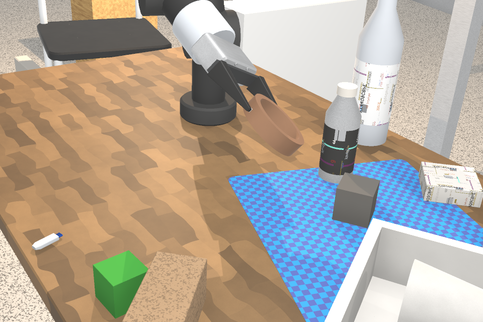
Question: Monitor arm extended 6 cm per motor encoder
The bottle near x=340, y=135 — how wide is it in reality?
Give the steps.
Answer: Depth ≈ 88.9 cm
Edge pixels: (323, 130), (358, 135)
Span in the image = √((358 - 323)² + (135 - 130)²) = 35 px
Focal length ≈ 590 px
Real span = depth × span in the image / focal length = 88.9 × 35 / 590 = 5.3 cm
